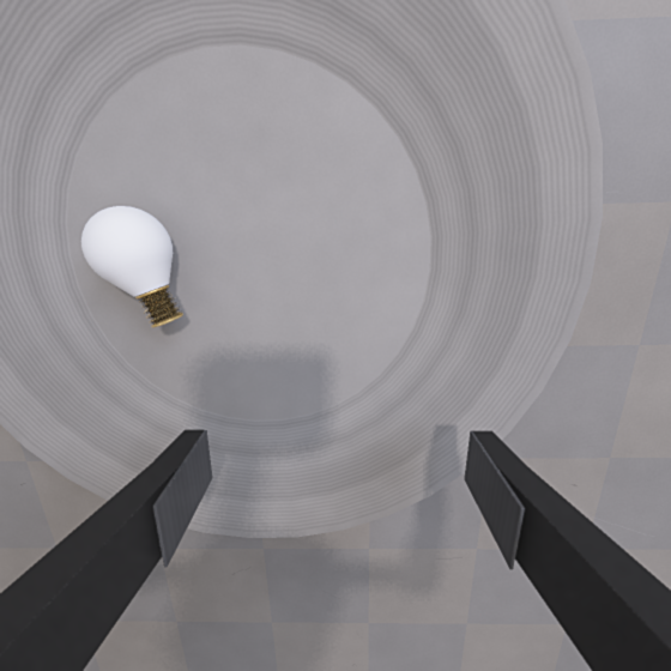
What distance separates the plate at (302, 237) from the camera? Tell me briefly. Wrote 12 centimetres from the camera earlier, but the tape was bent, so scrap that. Maybe 12.8 centimetres.
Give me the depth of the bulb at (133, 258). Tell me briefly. Maybe 10.8 centimetres.
